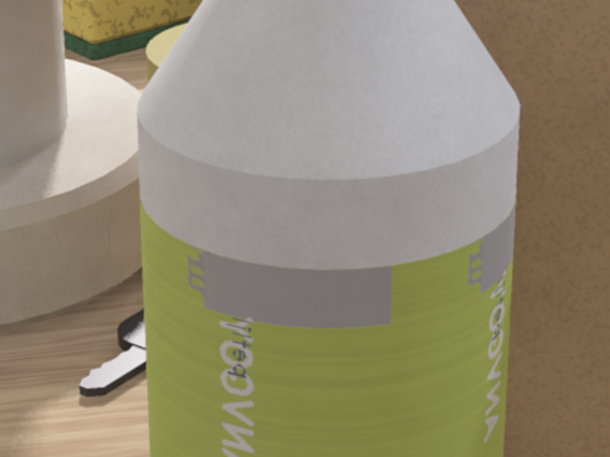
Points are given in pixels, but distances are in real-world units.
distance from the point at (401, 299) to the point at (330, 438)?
2.9cm
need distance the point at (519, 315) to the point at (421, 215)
9.8cm
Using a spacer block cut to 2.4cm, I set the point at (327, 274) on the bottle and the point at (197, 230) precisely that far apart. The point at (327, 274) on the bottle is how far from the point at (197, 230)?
2.4cm
